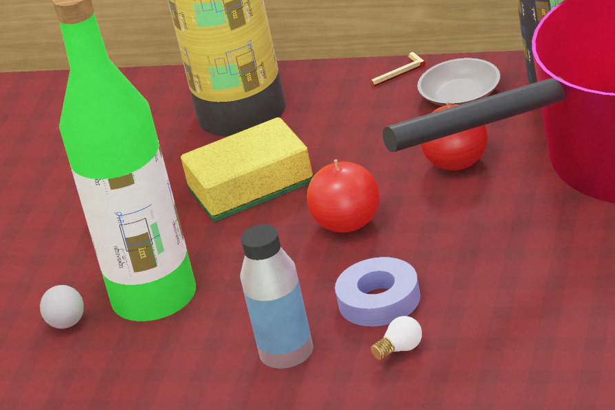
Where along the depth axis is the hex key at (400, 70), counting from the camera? Estimated at 2.02 metres.
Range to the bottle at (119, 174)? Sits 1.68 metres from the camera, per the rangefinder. Depth: 1.68 metres.
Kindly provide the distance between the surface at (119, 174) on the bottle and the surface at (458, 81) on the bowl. Straight line: 0.44 metres.
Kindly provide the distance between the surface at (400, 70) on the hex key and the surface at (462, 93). Straight line: 0.08 metres.
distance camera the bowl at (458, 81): It's 1.98 metres away.
